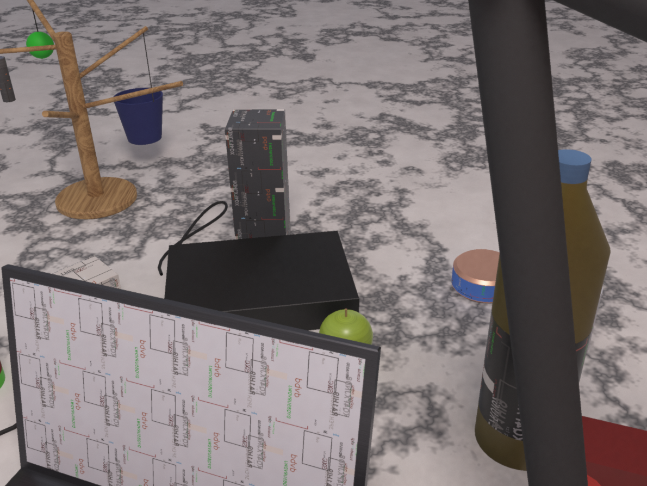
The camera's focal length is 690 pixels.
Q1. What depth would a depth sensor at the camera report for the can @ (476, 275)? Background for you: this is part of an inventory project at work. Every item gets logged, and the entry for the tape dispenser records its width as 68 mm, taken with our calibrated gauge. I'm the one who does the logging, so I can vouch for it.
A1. 891 mm

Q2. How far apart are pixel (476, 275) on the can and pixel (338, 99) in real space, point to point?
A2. 775 mm

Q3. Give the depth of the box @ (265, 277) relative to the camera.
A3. 880 mm

